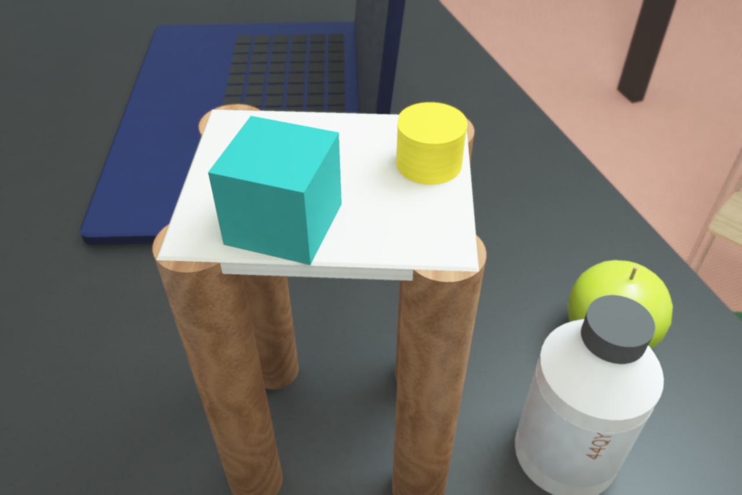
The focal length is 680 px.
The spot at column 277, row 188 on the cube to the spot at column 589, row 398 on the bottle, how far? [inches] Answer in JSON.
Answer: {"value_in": 7.3}
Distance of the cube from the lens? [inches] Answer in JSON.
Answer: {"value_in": 8.5}
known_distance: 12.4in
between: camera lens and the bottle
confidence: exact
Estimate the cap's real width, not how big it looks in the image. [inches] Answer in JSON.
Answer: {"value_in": 1}
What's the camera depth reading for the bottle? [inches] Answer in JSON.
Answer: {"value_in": 12.4}
